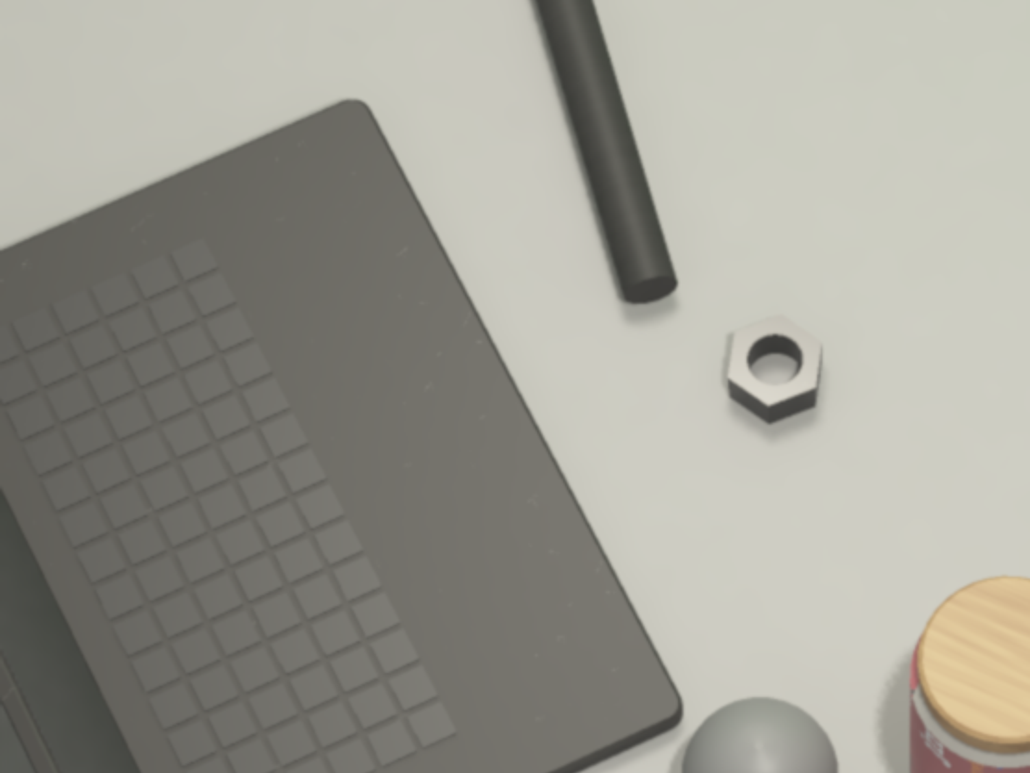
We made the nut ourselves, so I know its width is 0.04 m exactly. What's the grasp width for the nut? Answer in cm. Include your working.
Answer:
Actual size = 4.0 cm (as stated)
Answer: 4.0 cm
